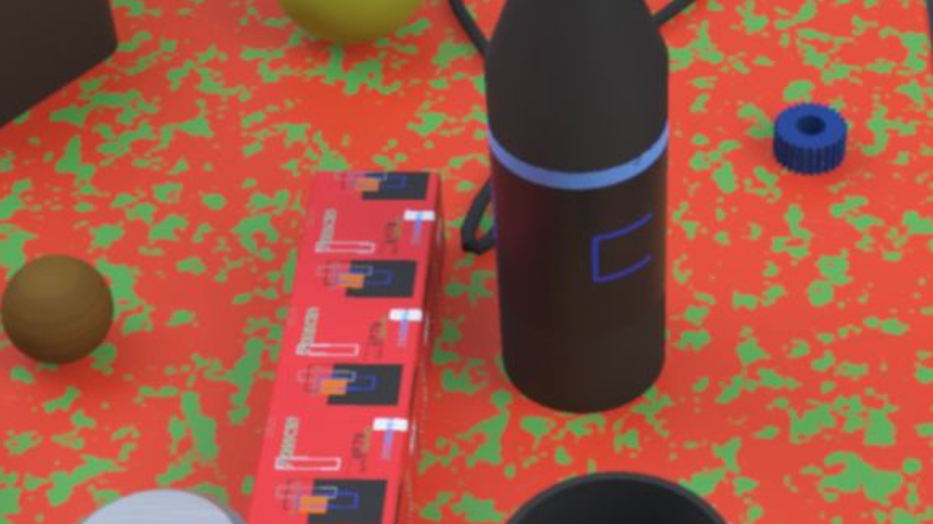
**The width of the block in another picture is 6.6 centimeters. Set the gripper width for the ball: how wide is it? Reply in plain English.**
Roughly 3.9 centimeters.

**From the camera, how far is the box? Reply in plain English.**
Estimated at 70.6 centimeters.

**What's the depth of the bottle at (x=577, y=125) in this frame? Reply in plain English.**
Depth: 66.7 centimeters.

